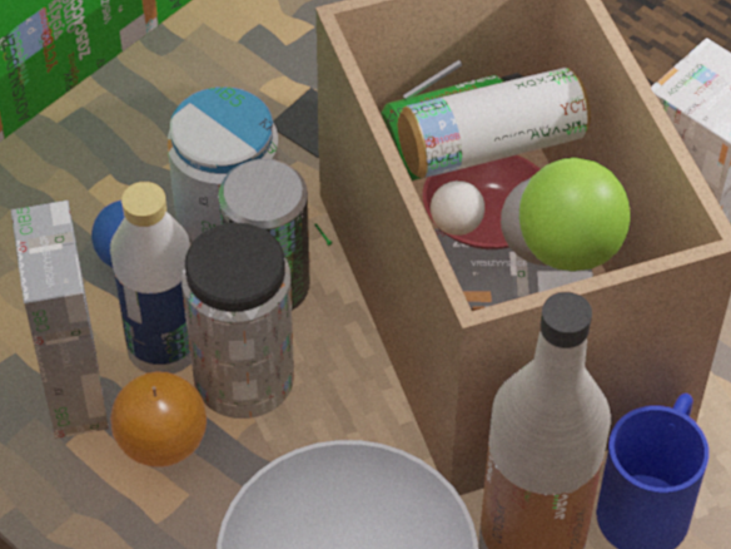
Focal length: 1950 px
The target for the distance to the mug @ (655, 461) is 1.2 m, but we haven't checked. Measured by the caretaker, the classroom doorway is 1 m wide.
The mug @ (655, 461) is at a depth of 1.4 m.
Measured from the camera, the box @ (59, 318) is 1.3 m away.
